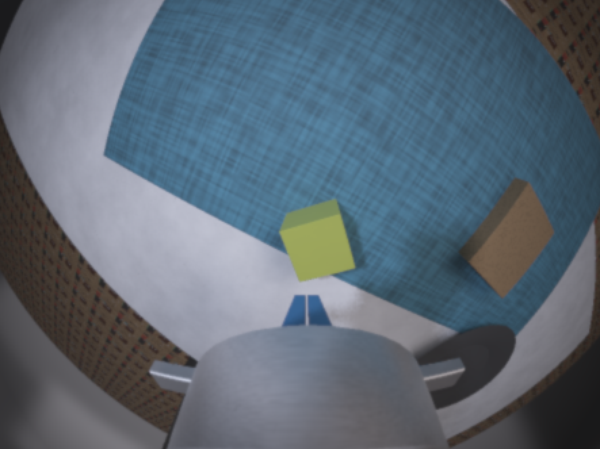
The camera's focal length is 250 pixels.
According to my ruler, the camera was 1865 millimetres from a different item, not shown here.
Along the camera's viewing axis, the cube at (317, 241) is 176 millimetres out.
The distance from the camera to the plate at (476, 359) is 272 millimetres.
